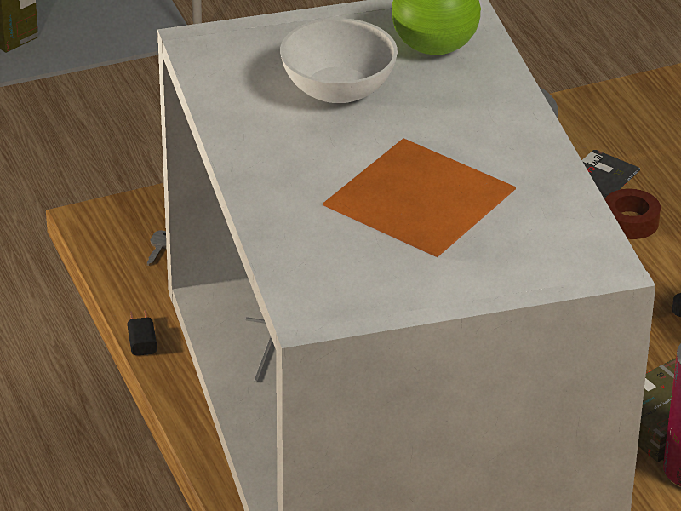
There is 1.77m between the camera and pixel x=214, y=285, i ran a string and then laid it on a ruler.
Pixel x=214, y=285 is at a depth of 1.77m.
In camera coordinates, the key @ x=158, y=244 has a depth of 1.82m.
